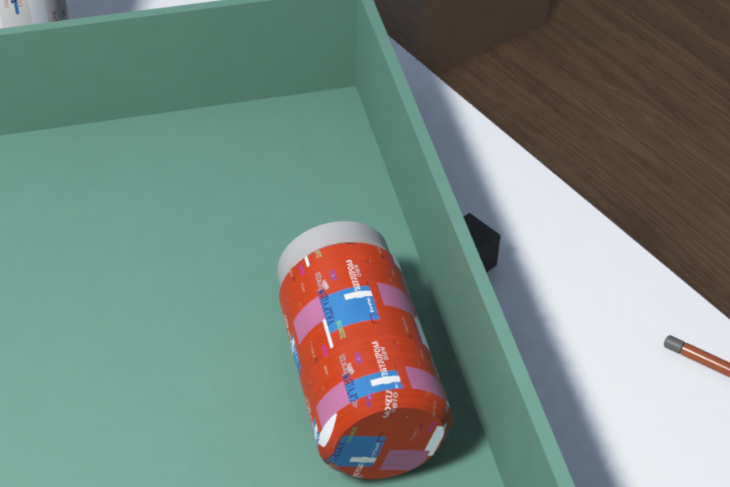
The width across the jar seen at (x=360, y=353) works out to 61 millimeters.
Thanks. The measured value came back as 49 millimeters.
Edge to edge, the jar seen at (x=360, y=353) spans 49 millimeters.
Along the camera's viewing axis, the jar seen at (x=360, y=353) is 499 millimeters out.
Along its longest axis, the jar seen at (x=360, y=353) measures 102 millimeters.
